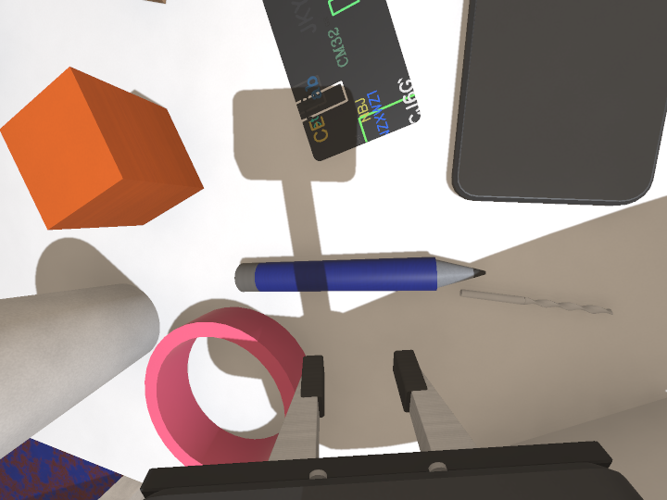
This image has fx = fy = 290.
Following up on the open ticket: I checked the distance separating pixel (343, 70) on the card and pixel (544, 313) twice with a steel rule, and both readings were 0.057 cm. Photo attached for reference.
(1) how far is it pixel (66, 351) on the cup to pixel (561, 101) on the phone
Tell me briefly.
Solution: Around 23.2 cm, point to point.
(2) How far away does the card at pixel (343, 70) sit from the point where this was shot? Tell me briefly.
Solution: It's about 13.8 cm away.
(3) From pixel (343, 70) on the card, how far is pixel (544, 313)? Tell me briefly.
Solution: Roughly 14.6 cm. The 0.057 cm figure must have the wrong number or unit.
